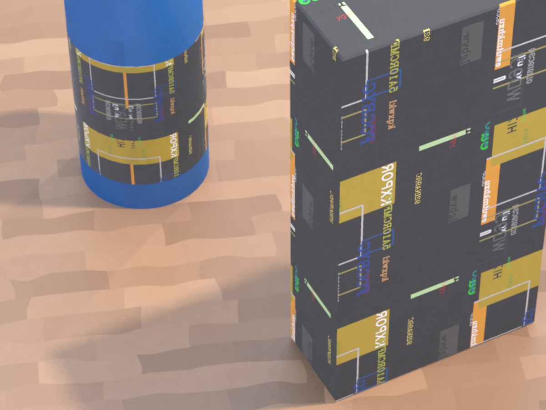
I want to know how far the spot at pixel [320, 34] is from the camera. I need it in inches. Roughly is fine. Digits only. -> 28
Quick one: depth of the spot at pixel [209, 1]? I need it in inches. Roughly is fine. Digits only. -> 39
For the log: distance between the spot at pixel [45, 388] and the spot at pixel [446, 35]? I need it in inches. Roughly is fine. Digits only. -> 9
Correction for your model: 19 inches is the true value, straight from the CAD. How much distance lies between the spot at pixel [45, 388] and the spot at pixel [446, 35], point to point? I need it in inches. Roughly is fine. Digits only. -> 19
